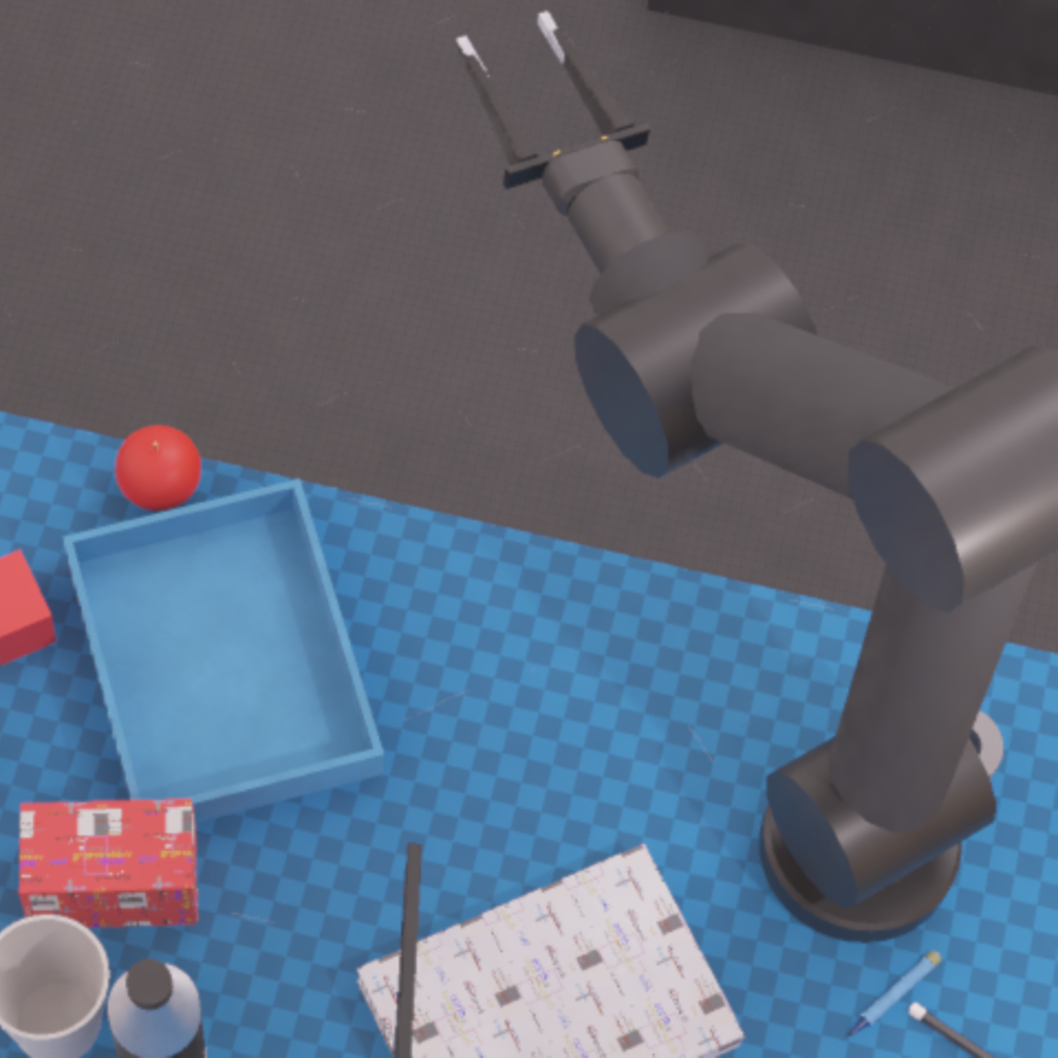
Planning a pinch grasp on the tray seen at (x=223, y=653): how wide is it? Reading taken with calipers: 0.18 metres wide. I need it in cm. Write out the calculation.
Physical size = 18.0 cm (as stated)
There's nothing to calculate: the width is 18.0 cm.
